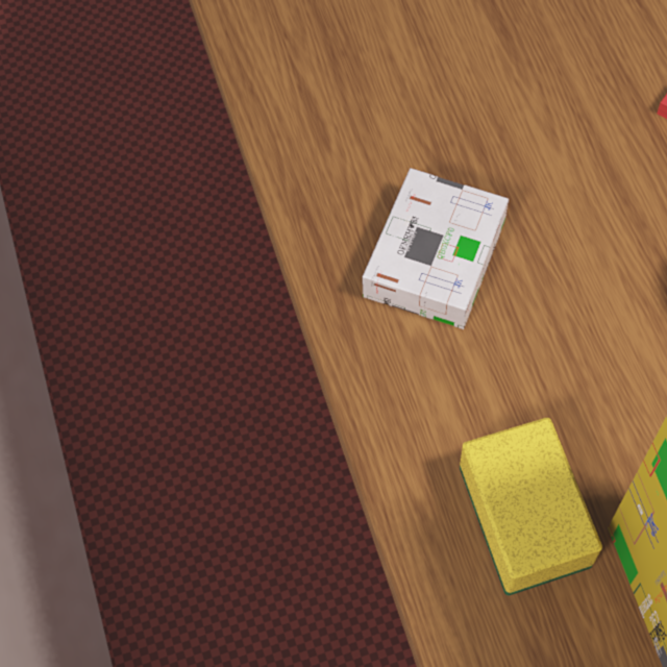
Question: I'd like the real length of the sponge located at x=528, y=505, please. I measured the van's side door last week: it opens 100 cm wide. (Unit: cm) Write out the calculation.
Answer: Distance ≈ 68.6 cm
Opposite edges: (503, 430), (556, 578)
Apparent span = √((556 − 503)² + (578 − 430)²) = 157 px
Focal length ≈ 1190 px
Physical span = distance × apparent span ÷ focal length = 68.6 × 157 ÷ 1190 = 9.1 cm
